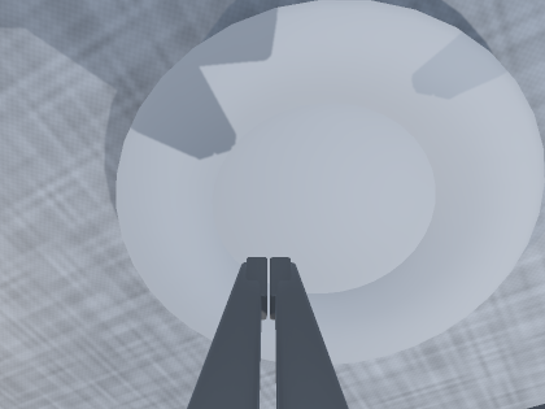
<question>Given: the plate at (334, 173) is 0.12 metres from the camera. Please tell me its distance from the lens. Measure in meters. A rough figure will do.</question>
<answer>0.12</answer>
